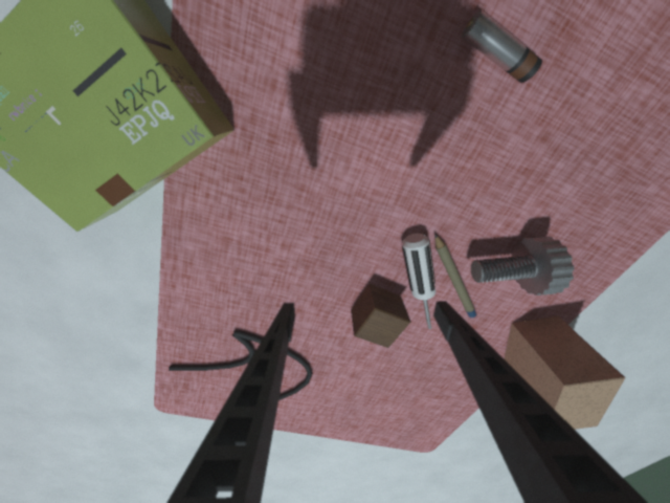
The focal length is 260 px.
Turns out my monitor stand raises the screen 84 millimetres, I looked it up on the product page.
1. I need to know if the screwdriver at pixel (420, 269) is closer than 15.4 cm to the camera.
nope
